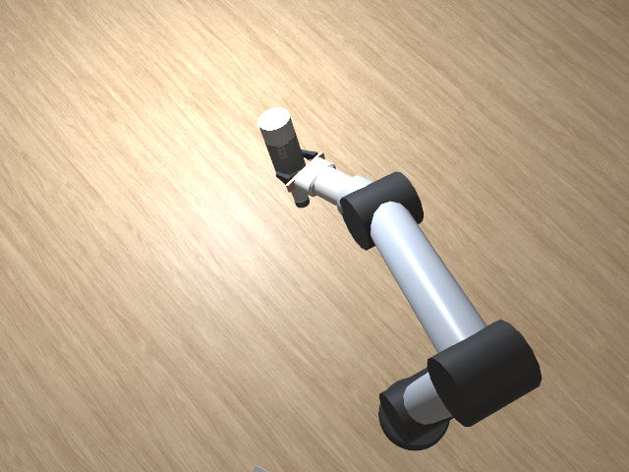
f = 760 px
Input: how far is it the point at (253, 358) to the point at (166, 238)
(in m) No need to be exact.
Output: 0.3
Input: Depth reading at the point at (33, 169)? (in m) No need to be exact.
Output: 1.7
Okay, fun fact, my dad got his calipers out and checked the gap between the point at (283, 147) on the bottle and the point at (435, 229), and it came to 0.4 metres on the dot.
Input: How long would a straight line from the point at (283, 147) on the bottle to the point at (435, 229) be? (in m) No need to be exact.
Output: 0.4
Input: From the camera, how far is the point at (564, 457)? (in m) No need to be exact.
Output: 1.3
